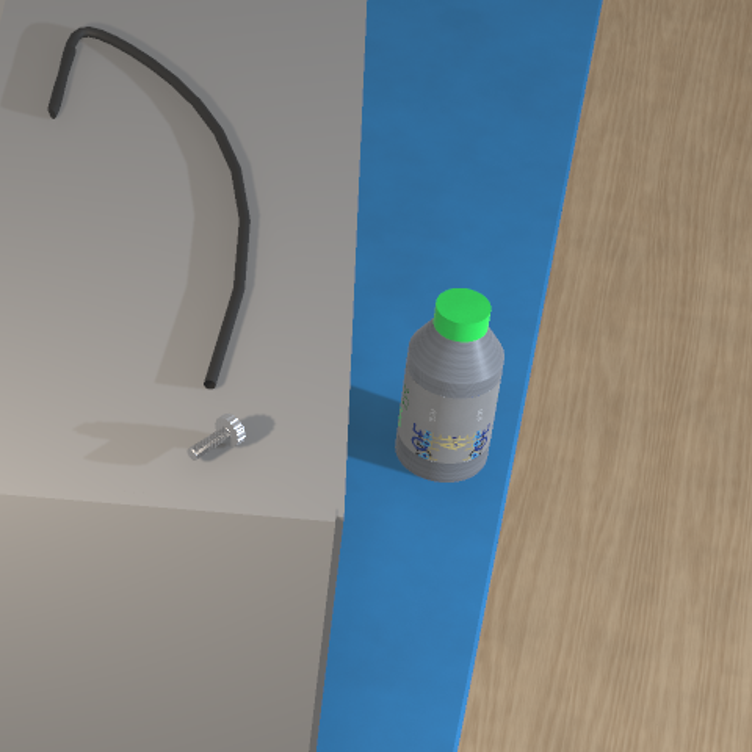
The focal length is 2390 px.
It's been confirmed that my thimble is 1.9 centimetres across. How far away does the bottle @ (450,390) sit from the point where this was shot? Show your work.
Actual span ~ 5.0 cm
Edge pixels: (405, 378), (496, 392)
Span in the image = sqrt((496 - 405)**2 + (392 - 378)**2) = 92 px
Depth = focal length * actual span / span in the image = 2390 * 5.0 / 92 = 129.9 cm
